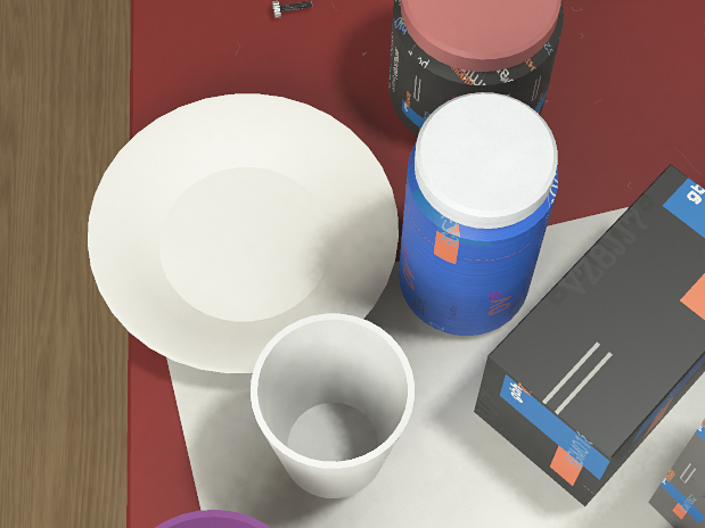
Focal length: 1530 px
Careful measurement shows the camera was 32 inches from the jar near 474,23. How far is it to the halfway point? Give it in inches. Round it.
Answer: 16 inches
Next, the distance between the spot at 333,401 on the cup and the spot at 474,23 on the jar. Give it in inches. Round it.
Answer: 9 inches
